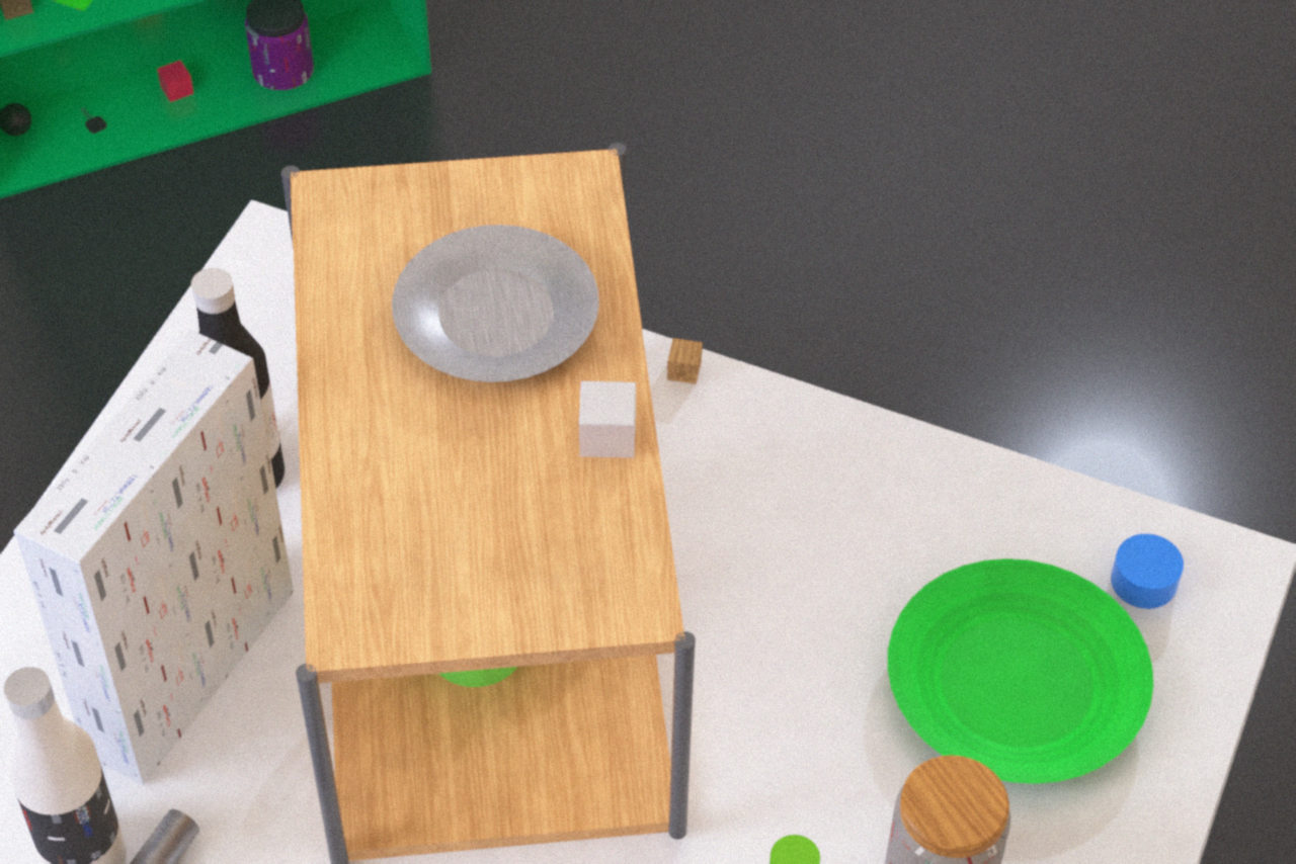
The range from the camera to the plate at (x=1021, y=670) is 6.4 feet.
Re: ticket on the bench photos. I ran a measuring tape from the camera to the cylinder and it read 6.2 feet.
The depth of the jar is 5.4 feet.
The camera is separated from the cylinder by 6.2 feet.
